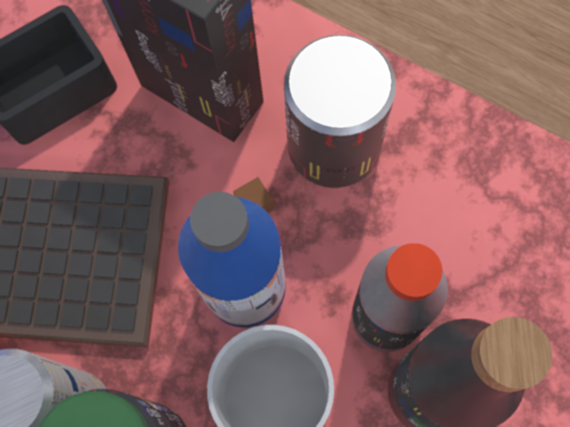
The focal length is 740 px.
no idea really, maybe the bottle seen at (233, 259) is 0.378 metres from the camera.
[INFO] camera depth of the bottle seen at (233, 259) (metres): 0.411
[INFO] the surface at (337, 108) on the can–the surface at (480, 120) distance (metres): 0.167
